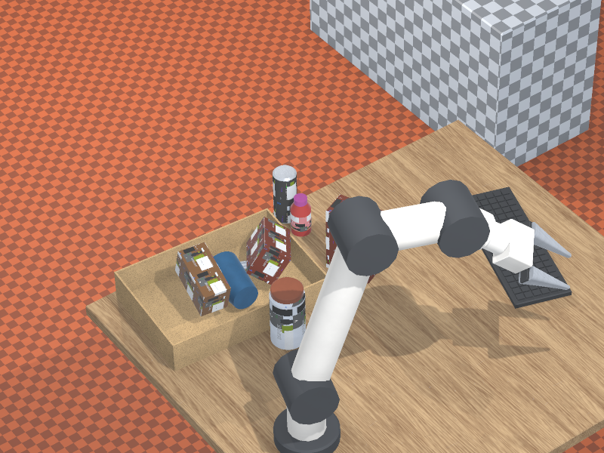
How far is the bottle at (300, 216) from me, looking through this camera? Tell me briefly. 4.74 m from the camera.
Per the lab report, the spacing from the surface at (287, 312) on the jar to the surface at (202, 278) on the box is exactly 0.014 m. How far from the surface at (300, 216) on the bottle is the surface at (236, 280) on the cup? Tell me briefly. Just about 0.26 m.
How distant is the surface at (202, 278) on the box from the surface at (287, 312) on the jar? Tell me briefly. I think there's been a mix-up: it looks like 0.2 m, not 0.014 m.
